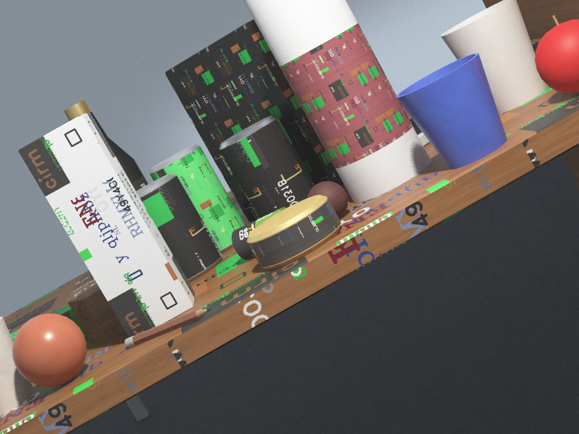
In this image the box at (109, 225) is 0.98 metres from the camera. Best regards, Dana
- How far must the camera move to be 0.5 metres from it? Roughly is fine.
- 0.48 metres
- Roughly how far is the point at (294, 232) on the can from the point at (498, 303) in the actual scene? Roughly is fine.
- 2.55 metres
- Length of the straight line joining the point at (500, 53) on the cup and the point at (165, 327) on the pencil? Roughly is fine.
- 0.44 metres
